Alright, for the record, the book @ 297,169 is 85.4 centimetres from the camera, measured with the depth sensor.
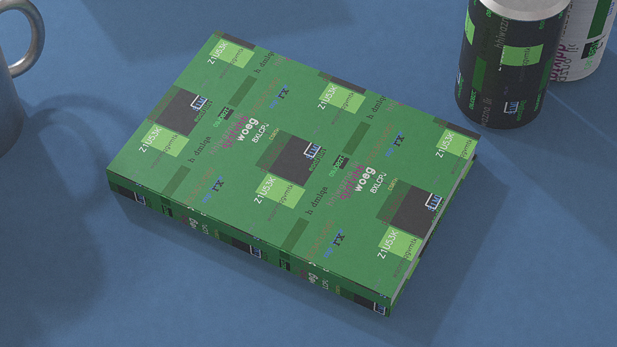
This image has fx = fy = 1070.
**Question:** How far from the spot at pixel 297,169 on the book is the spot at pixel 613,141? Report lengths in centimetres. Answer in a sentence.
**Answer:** In the real scene, the spot at pixel 297,169 on the book and the spot at pixel 613,141 are separated by 27.2 centimetres, point to point.

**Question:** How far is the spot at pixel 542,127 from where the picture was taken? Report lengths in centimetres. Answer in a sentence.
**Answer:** The depth of the spot at pixel 542,127 is 91.3 centimetres.

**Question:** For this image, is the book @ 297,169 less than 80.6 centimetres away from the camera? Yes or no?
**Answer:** No.

